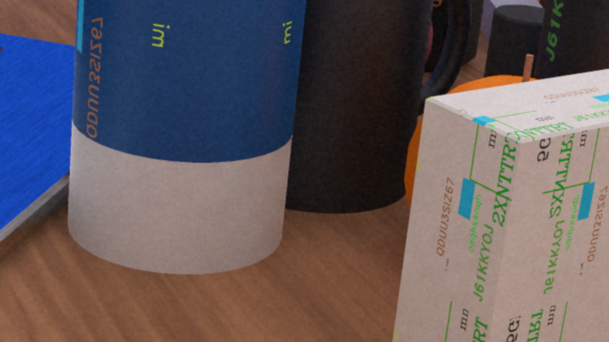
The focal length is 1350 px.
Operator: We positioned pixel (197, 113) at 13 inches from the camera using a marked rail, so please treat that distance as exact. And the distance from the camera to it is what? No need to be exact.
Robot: The camera is 13 inches from pixel (197, 113).
